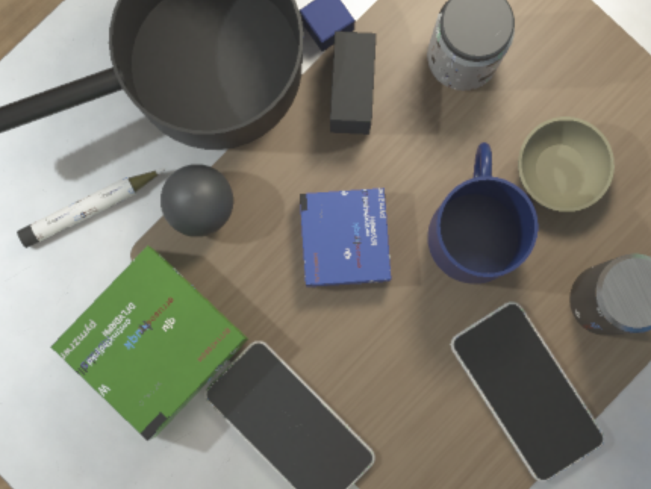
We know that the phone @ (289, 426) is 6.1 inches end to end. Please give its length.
6.1 inches

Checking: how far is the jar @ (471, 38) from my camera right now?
41 inches

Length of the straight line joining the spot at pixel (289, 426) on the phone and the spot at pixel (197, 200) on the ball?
8.7 inches

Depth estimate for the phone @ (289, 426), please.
44.2 inches

